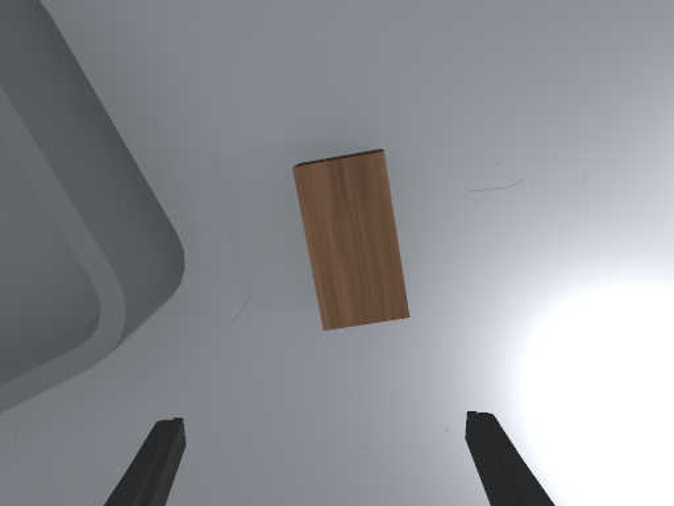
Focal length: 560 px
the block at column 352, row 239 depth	0.185 metres
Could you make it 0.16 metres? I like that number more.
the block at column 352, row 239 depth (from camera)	0.185 metres
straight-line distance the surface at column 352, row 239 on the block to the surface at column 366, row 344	0.049 metres
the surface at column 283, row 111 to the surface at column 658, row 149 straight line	0.13 metres
